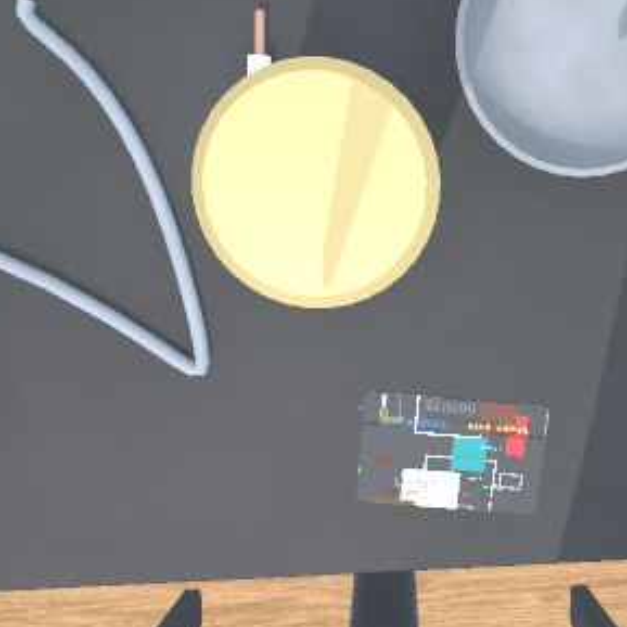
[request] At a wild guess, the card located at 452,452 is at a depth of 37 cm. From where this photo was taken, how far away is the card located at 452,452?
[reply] The camera is 31.8 cm from the card located at 452,452.
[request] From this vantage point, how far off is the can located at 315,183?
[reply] I'd estimate 18.2 cm.
